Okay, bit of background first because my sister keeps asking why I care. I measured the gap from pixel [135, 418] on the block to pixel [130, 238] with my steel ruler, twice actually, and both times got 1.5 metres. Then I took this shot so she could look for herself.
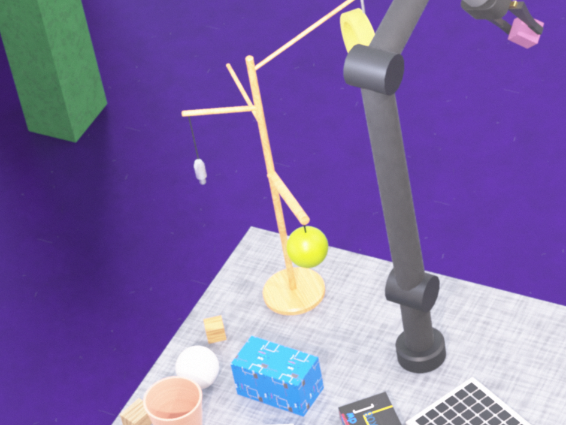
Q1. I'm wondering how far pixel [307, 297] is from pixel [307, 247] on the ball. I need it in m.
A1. 0.28 metres

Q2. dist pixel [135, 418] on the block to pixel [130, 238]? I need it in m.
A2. 1.5 metres

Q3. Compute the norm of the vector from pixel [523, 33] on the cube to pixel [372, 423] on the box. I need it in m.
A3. 0.66 metres

